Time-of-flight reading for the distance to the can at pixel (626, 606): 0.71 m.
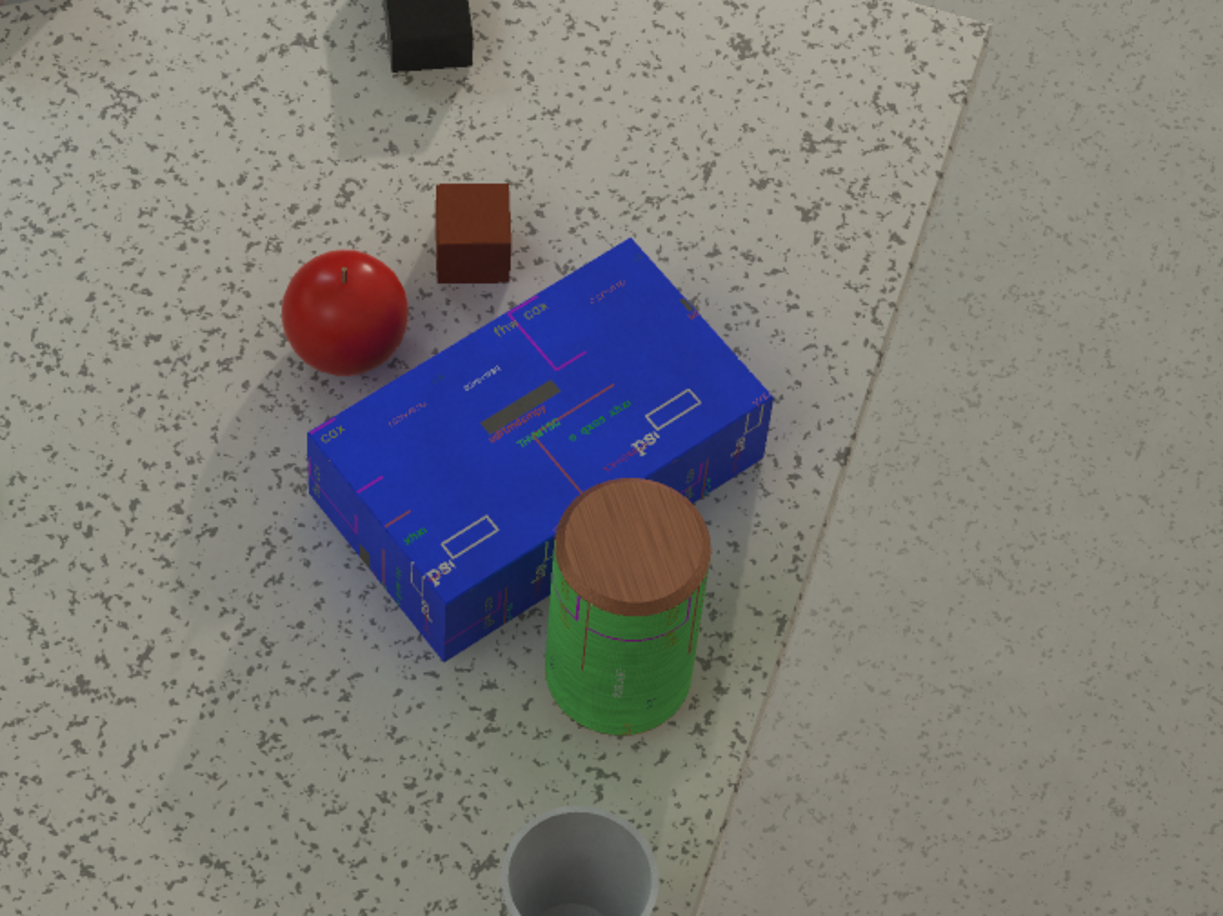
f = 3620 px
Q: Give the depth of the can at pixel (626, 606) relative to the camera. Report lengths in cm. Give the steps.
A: Distance ~ 71.0 cm (as stated)
Answer: 71.0 cm
